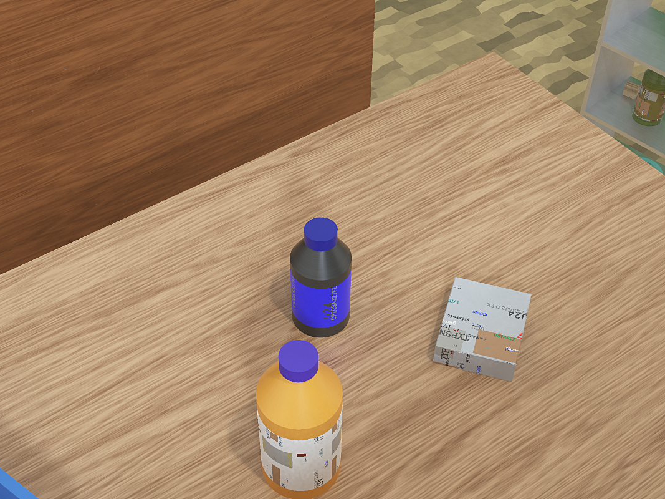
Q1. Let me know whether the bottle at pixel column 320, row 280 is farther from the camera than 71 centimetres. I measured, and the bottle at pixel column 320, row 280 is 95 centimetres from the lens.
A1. Yep.

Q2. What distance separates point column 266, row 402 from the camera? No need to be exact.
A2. 81 centimetres.

